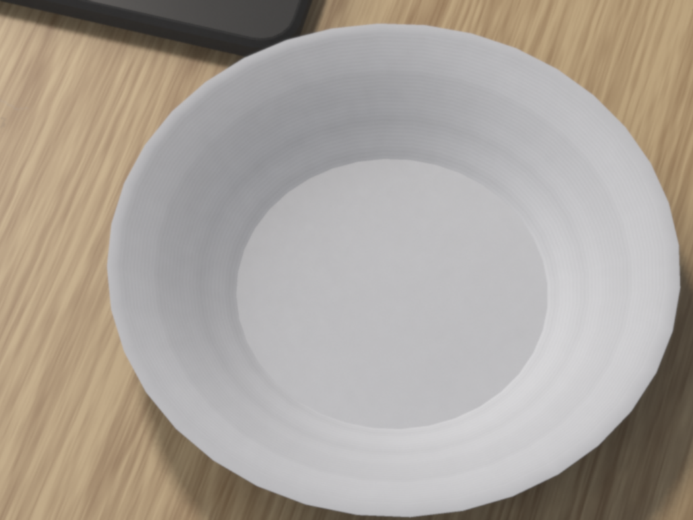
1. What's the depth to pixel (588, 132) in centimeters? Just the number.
62.7
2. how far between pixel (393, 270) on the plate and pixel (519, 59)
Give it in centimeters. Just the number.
6.4
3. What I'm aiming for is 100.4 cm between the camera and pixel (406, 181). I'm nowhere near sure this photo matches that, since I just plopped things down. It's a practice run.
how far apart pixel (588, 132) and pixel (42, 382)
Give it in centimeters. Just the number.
15.1
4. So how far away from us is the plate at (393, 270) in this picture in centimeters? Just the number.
62.2
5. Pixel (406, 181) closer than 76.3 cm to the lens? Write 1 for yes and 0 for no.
1
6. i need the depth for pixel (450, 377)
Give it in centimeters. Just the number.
60.6
